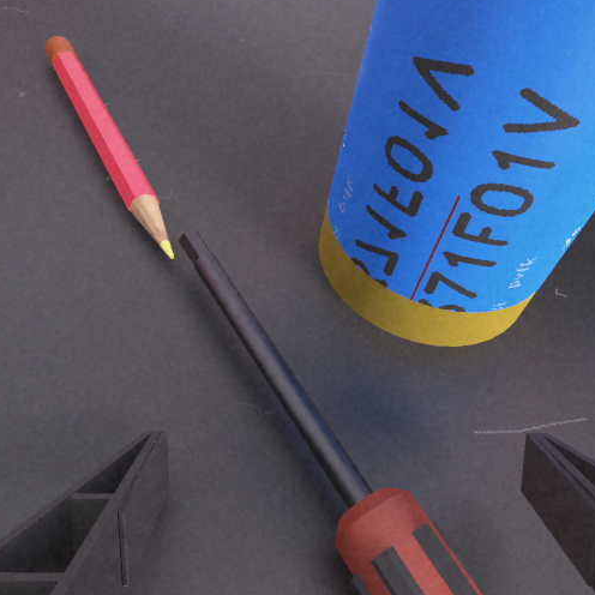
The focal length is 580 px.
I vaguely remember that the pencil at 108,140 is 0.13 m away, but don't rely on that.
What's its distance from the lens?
roughly 0.178 m

